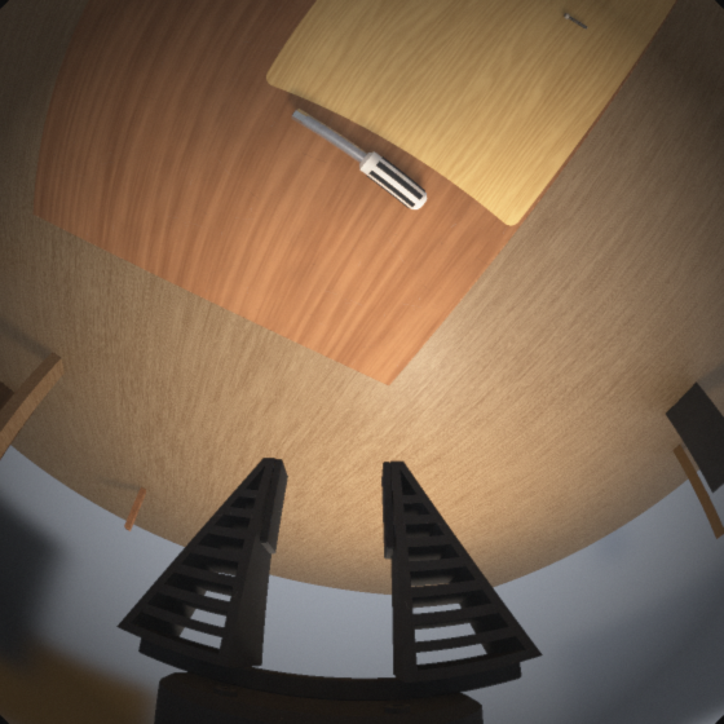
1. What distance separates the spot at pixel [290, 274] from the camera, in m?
0.271 m
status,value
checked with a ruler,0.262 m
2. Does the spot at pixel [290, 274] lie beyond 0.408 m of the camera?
no
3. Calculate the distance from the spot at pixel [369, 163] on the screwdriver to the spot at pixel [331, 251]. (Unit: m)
0.082 m
